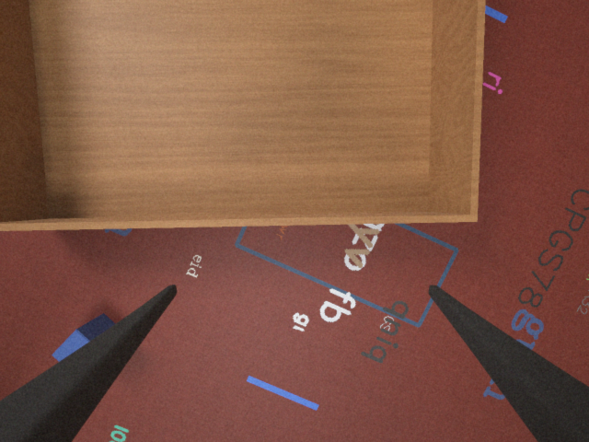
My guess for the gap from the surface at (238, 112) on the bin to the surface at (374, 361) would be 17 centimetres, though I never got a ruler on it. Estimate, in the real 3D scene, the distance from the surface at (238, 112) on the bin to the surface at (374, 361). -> approx. 23.2 centimetres
